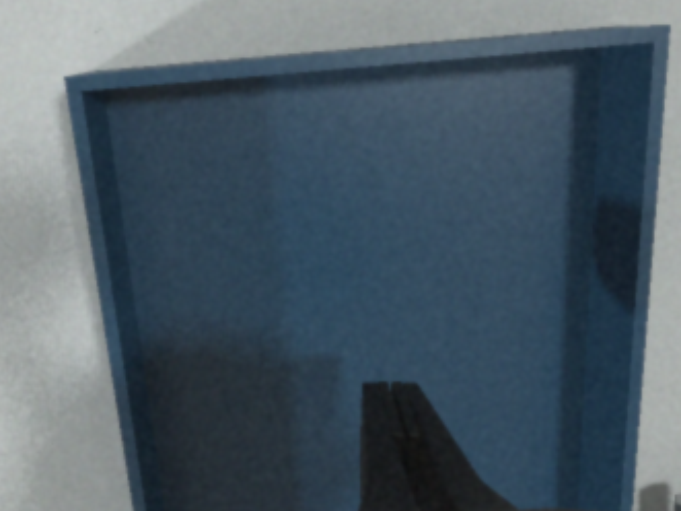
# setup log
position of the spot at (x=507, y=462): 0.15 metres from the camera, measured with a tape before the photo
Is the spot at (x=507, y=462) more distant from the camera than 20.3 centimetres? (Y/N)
N
